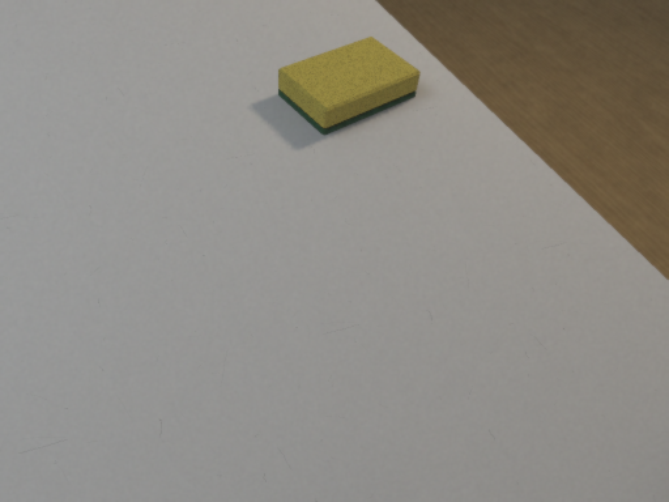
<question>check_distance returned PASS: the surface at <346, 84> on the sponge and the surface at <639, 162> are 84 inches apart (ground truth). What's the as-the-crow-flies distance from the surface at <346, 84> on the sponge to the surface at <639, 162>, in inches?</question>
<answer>84 inches</answer>
